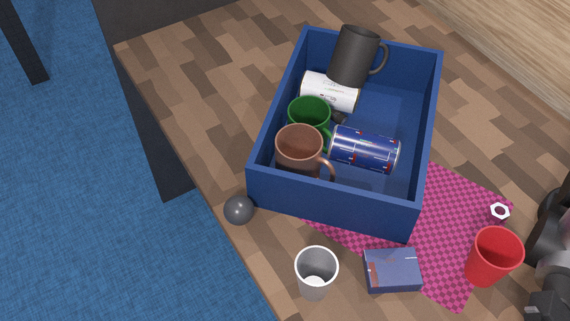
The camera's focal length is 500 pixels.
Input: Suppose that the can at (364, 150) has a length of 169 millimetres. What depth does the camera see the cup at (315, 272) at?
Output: About 1180 millimetres
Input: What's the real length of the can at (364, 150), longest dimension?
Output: 169 millimetres
